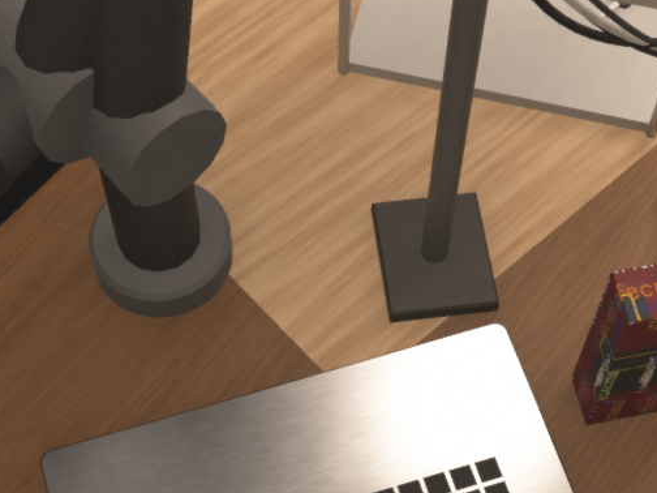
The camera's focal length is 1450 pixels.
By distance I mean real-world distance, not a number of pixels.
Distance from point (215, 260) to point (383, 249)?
128 mm
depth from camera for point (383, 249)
1097 mm
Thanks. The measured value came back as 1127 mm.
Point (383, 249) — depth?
1127 mm
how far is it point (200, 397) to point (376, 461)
142 mm
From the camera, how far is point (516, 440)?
1055 mm
